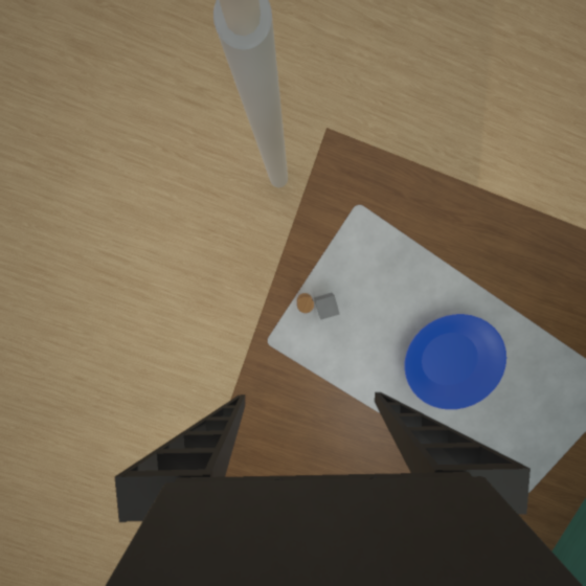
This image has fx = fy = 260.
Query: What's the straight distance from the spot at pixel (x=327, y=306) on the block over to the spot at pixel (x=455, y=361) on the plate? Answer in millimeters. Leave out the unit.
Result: 277
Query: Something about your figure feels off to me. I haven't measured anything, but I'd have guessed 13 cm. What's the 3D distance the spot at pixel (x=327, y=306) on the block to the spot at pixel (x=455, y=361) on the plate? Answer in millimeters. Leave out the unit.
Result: 277
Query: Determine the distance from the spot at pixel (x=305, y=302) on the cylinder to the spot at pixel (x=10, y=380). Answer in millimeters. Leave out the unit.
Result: 1956
